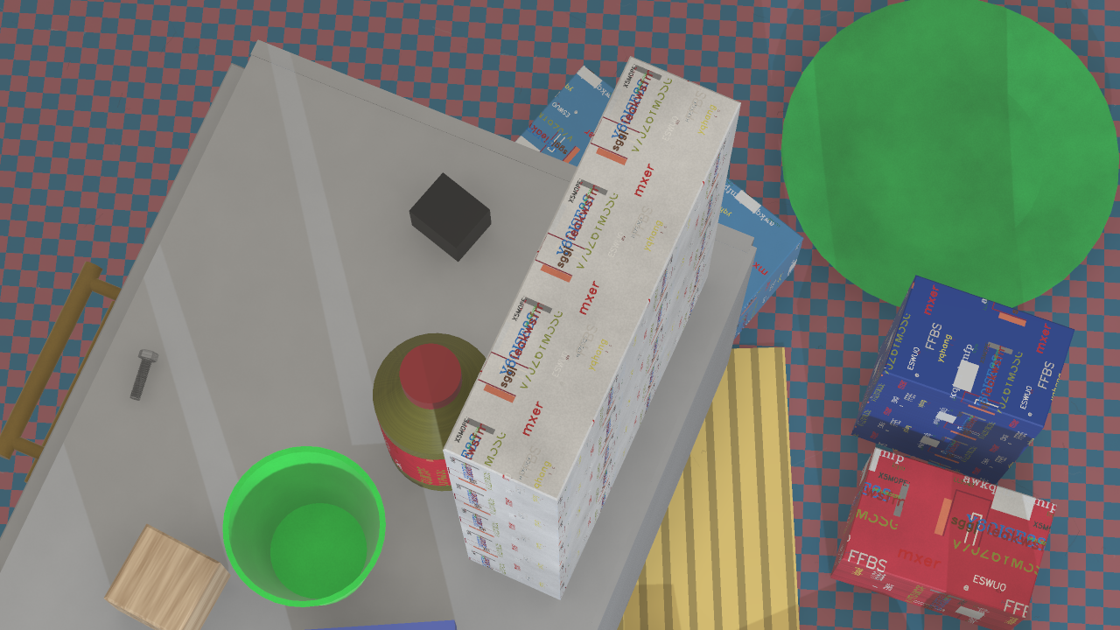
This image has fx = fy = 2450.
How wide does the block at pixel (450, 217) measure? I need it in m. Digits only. 0.037
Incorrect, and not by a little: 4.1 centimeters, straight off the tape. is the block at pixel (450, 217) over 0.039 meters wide yes
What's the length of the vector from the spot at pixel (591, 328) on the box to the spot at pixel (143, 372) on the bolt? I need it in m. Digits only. 0.399
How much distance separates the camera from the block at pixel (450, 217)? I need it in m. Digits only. 1.453
